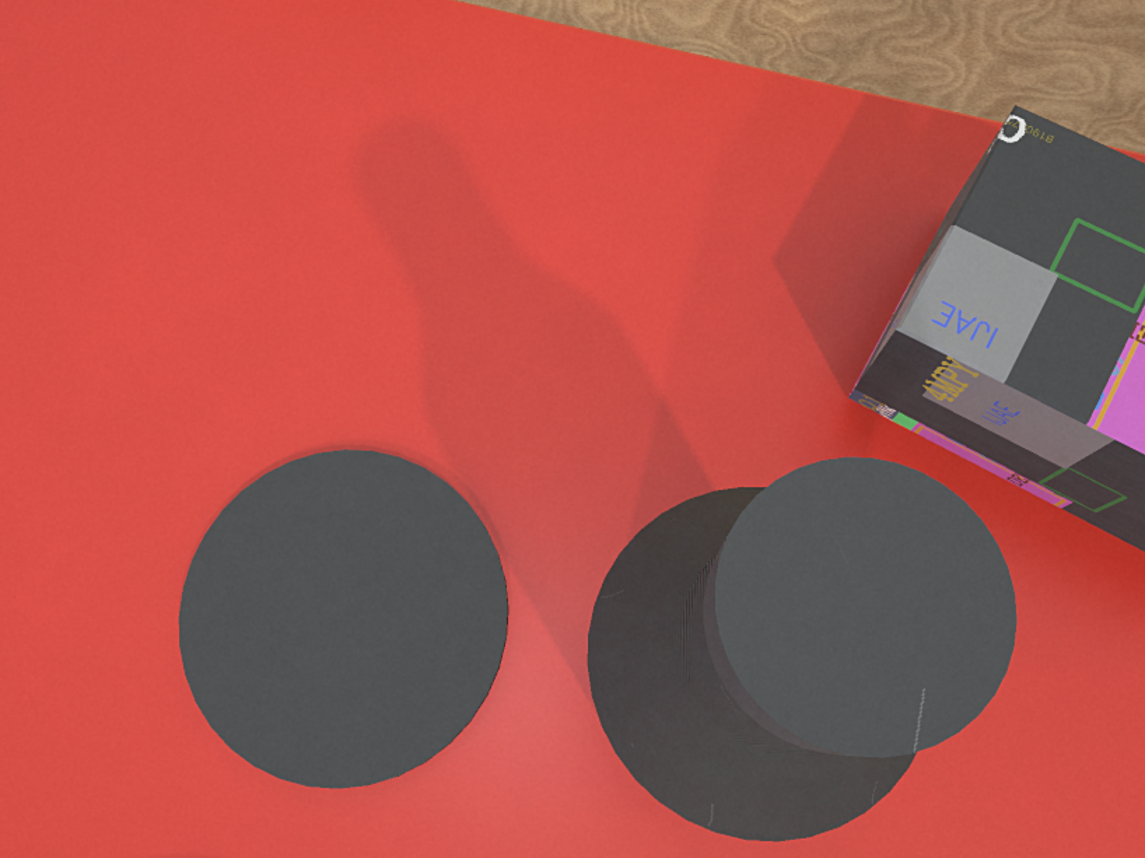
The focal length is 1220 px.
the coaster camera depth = 35.2 centimetres
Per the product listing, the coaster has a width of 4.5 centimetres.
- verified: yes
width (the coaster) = 4.5 centimetres
